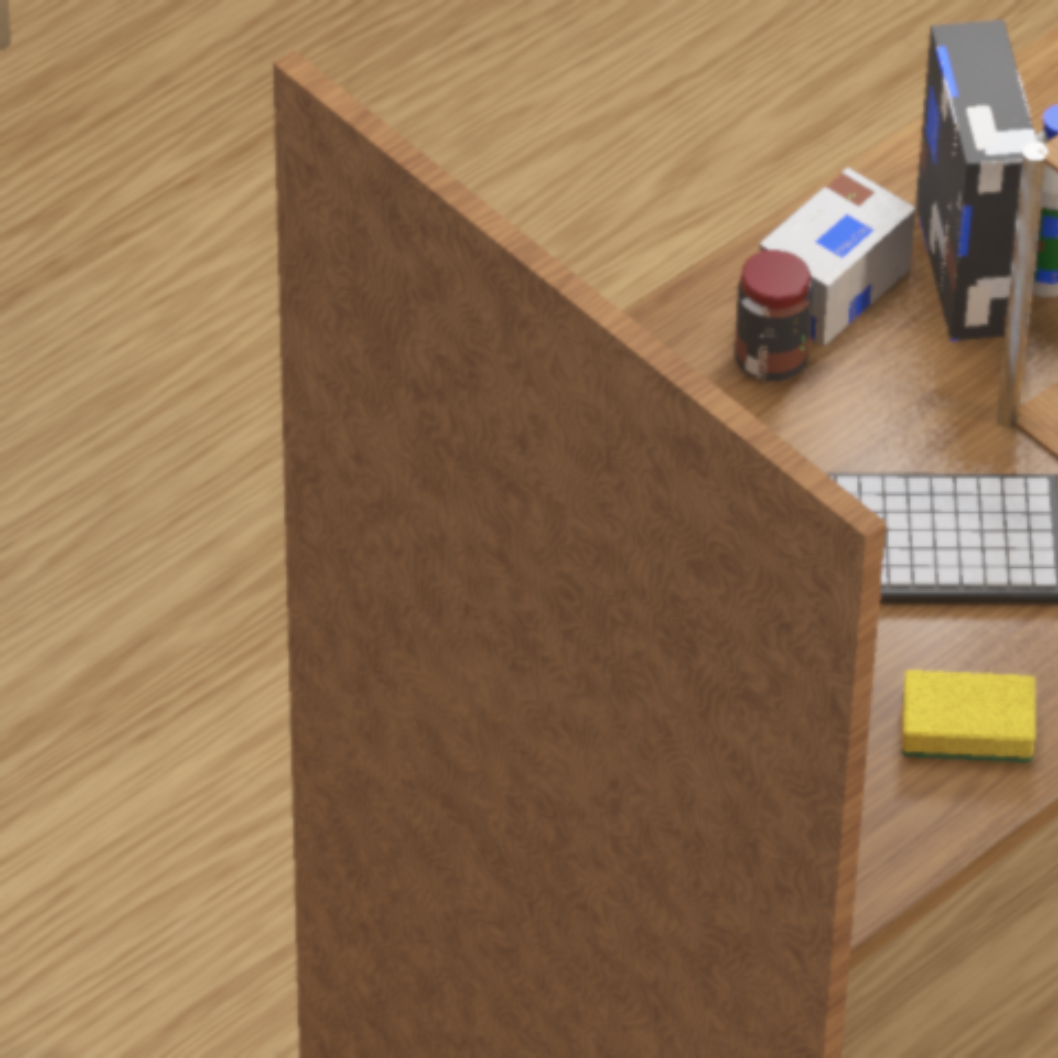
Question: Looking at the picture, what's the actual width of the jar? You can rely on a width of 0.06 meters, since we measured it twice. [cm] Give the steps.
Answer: Physical size ≈ 6.0 cm (given)
No estimate is needed, so the answer is 6.0 cm.
